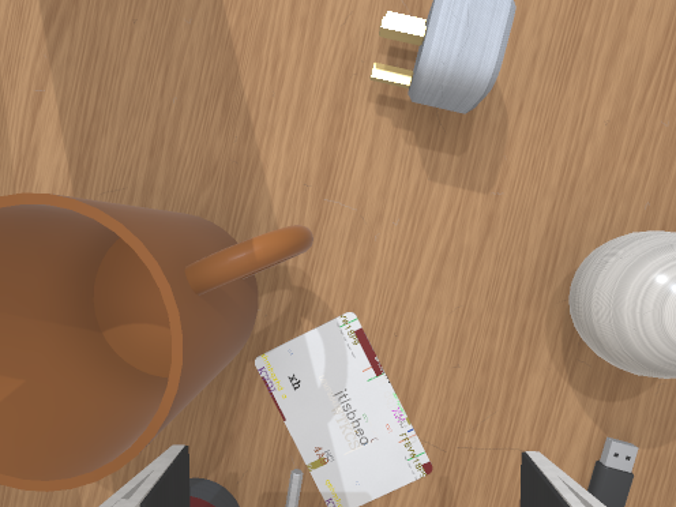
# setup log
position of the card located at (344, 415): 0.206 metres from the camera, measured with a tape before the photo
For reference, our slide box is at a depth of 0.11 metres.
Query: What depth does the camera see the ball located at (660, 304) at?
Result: The camera is 0.148 metres from the ball located at (660, 304).
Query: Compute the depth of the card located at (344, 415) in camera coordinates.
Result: 0.206 metres.
